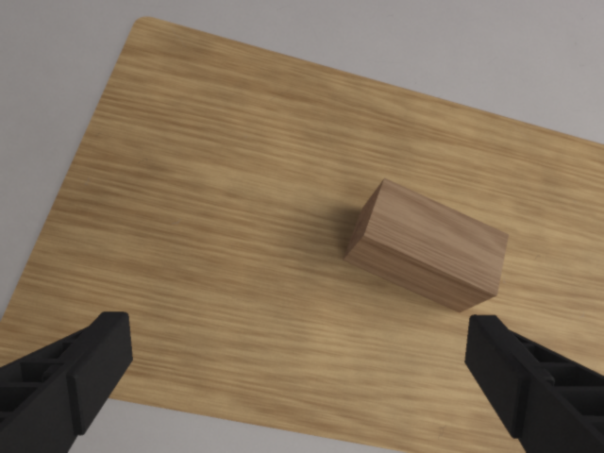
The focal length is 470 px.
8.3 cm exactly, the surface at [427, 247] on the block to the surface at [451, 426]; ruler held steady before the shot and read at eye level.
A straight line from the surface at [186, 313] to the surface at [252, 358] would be 3.6 cm long.
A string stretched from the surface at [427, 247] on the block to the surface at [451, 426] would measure 8.3 cm.
